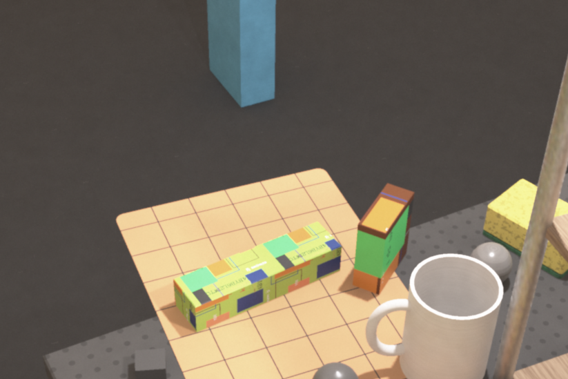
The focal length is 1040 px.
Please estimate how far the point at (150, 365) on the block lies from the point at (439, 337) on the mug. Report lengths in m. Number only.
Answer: 0.255
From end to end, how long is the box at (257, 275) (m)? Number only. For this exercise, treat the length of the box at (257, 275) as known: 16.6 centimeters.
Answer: 0.166
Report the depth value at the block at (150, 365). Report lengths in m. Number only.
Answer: 0.915
